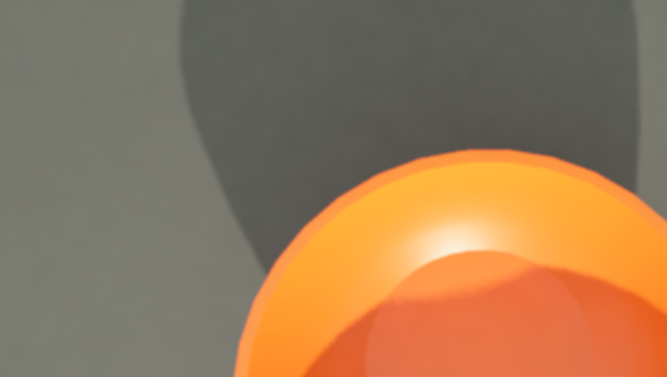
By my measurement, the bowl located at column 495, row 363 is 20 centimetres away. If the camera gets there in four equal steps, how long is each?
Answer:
5 centimetres
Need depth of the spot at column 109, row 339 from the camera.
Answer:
~21.6 centimetres
